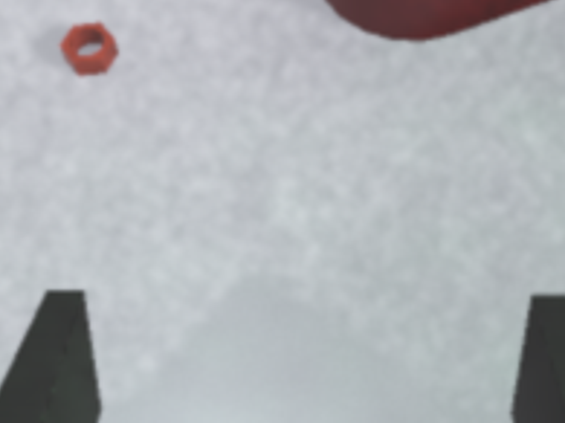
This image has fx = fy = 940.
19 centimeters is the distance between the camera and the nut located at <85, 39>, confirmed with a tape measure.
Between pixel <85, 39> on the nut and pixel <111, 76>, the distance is 1 centimeter.
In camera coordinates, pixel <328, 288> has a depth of 16.5 centimeters.
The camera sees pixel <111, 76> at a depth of 18.8 centimeters.
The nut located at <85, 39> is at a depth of 19 centimeters.
